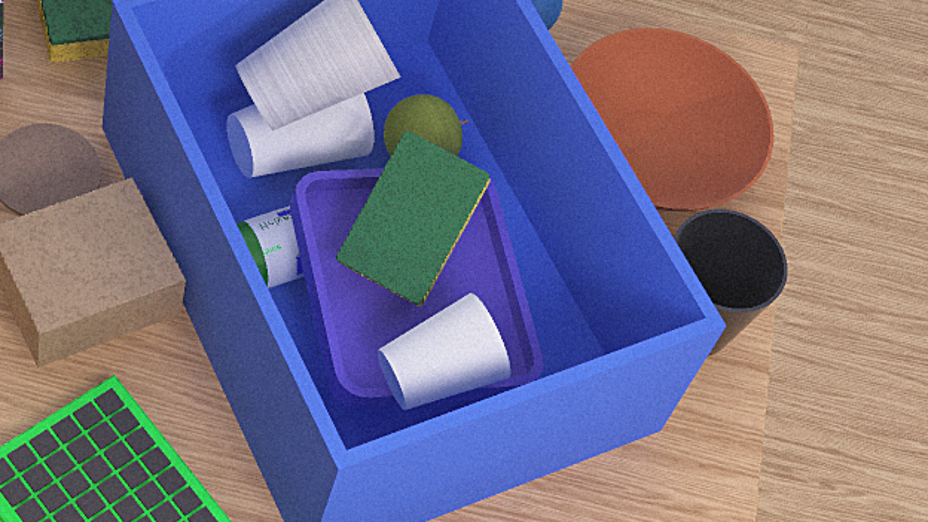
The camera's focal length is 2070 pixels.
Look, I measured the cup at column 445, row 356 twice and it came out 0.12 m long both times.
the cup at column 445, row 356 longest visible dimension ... 0.12 m.
